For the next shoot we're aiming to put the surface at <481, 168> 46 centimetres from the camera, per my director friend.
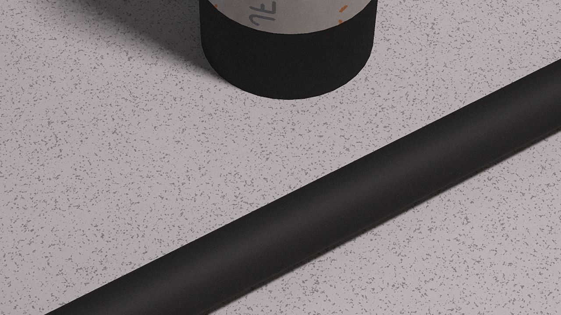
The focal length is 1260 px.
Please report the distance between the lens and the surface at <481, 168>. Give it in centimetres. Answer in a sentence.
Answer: It's roughly 50.8 cm from the lens.
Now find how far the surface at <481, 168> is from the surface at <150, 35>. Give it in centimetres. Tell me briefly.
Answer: Straight line: 15.6 cm.
